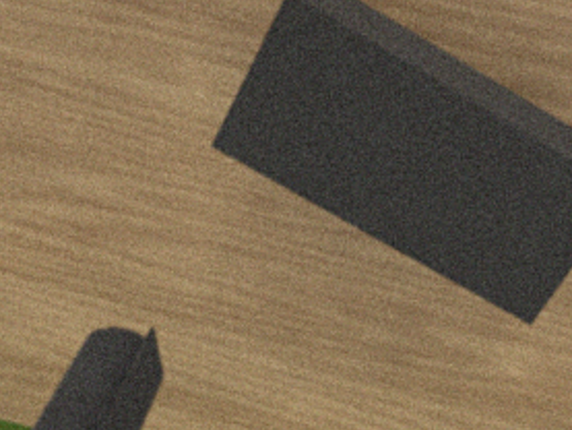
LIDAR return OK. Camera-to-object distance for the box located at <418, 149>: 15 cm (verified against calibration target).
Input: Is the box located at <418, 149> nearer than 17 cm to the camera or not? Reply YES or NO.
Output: YES
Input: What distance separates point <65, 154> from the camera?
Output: 23 cm
